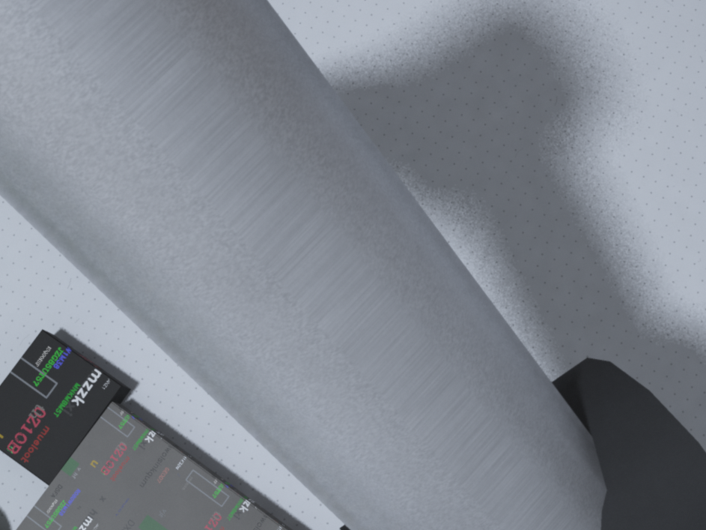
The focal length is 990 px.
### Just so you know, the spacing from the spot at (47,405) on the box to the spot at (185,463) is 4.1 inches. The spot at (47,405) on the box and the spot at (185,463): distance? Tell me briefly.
4.1 inches

